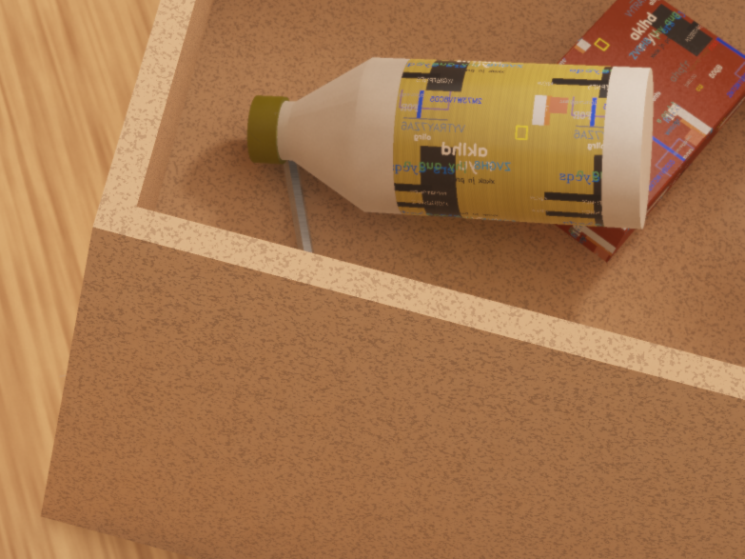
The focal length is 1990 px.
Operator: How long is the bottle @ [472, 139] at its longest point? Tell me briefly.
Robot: I'd say 17.1 cm.
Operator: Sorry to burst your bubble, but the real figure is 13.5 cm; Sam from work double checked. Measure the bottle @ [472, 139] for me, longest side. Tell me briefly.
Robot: It's 13.5 cm long.
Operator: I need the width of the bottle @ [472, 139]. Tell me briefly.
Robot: 5.2 cm
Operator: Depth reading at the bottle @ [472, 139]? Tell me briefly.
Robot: That's 64.8 cm.
